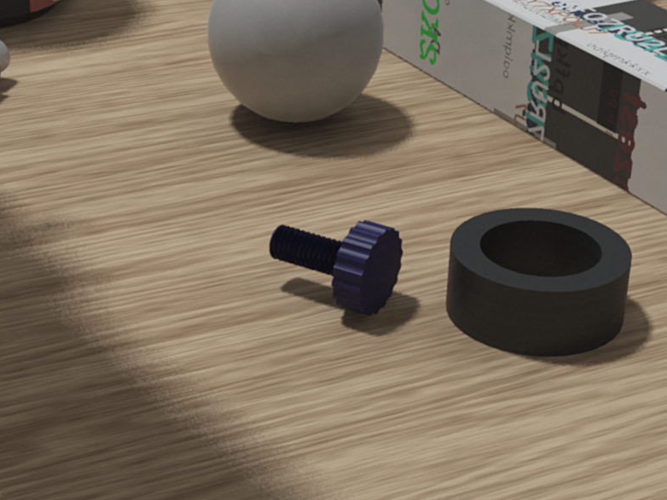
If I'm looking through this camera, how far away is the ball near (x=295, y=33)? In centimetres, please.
50.1 cm

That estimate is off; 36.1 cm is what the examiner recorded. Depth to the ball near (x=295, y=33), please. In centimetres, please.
36.1 cm

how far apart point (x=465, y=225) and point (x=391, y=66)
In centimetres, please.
12 cm

